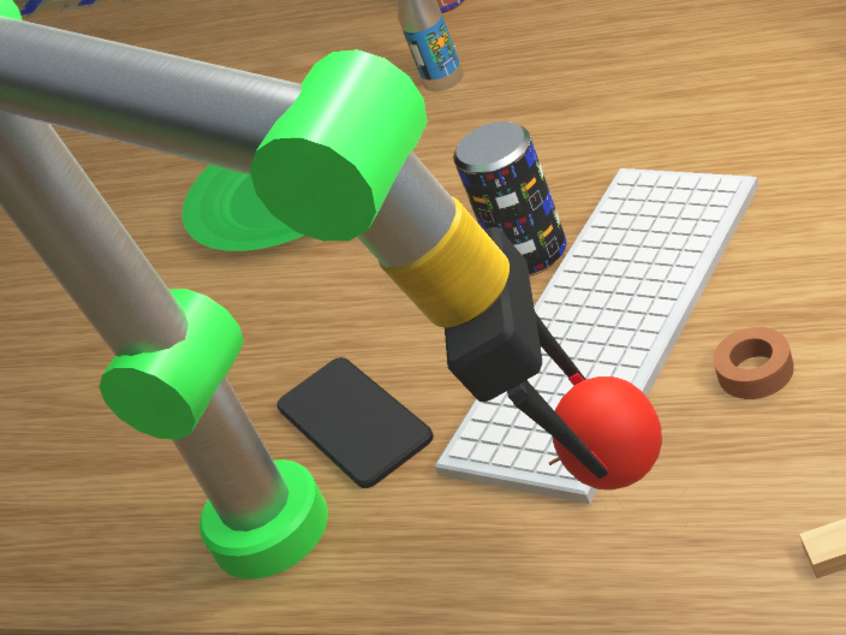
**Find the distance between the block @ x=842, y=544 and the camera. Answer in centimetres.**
approximately 100.5 cm

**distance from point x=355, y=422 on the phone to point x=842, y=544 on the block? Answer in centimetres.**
approximately 41.6 cm

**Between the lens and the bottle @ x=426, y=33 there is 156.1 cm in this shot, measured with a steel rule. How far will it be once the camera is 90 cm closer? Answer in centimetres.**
66.1 cm

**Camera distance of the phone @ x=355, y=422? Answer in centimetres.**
approximately 124.4 cm

